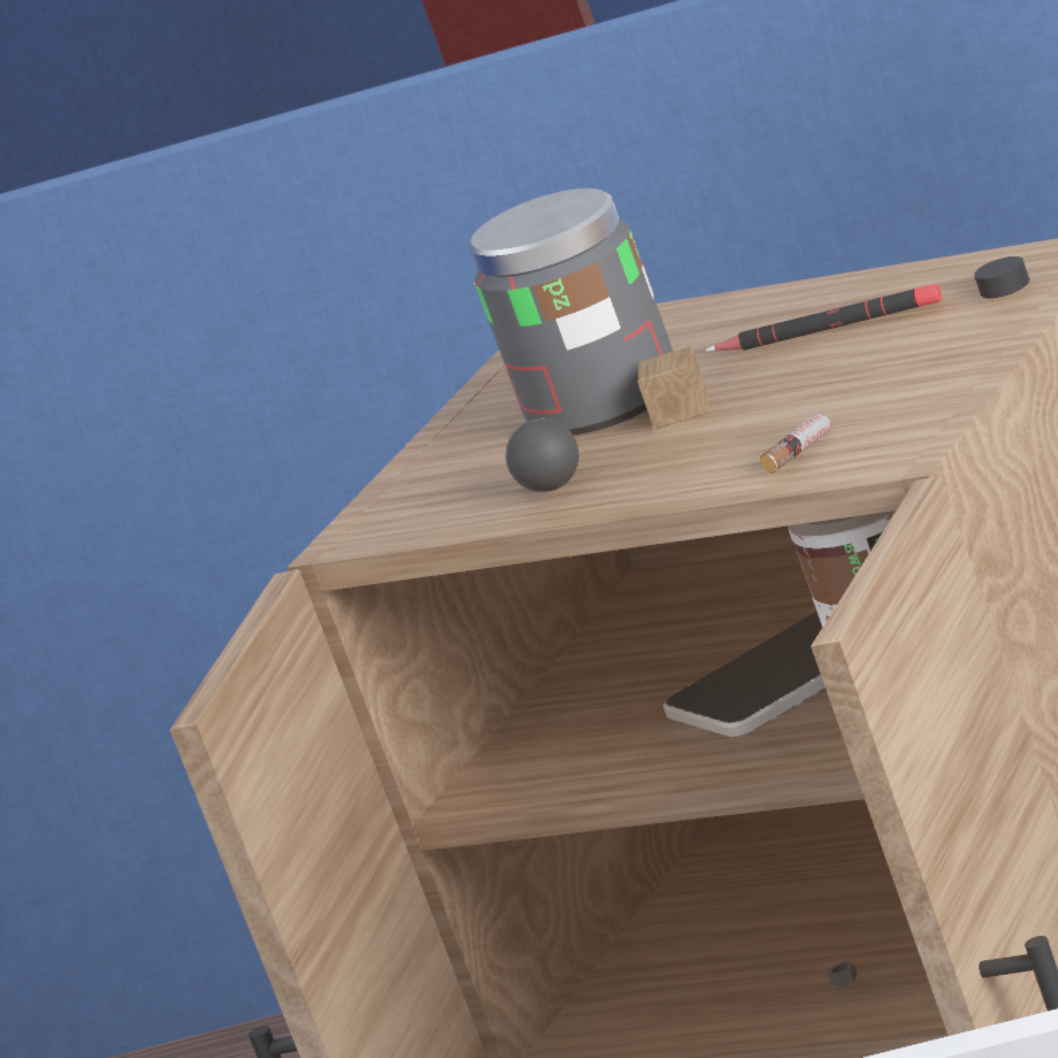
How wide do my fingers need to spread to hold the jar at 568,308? Approx. 0.08 metres
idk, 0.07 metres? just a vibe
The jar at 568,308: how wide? Approx. 0.08 metres
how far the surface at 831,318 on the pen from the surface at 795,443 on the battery Approx. 0.17 metres
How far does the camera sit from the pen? Approx. 3 metres
